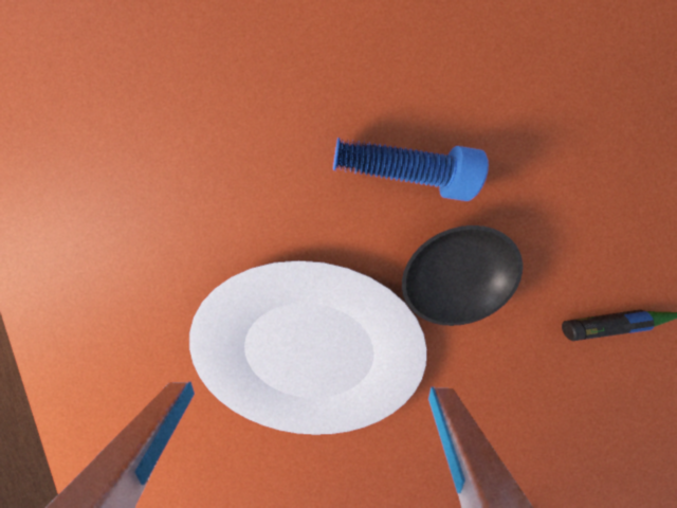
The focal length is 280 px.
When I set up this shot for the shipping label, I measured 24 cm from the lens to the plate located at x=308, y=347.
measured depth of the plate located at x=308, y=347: 24 cm
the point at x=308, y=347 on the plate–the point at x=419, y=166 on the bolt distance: 17 cm
